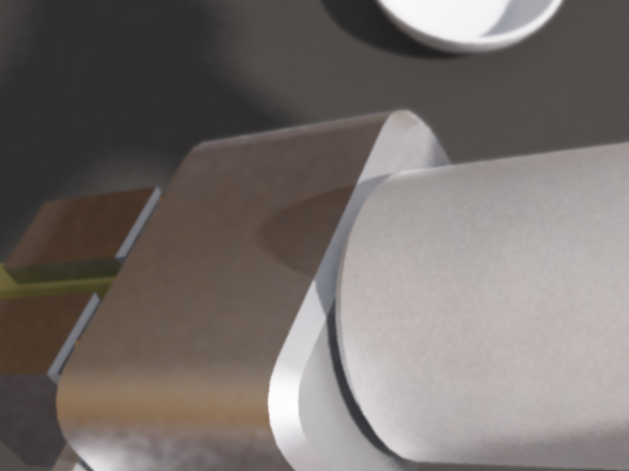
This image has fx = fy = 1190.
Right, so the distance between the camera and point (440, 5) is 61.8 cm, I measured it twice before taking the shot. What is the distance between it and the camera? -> 61.8 cm from the camera.
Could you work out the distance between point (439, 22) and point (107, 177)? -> I get 18.9 cm.
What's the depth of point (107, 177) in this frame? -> Depth: 55.4 cm.
